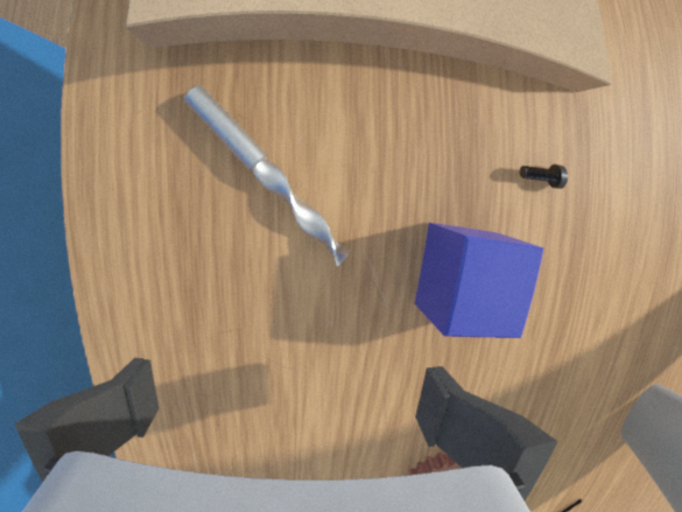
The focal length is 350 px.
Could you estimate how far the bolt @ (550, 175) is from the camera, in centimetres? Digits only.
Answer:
14.1
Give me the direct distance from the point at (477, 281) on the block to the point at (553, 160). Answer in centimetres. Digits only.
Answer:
8.6
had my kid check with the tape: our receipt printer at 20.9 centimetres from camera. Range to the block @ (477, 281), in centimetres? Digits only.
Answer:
11.6
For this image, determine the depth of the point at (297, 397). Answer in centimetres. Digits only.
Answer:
15.7
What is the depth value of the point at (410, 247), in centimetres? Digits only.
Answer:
14.8
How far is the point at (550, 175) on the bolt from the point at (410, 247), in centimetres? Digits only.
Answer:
7.6
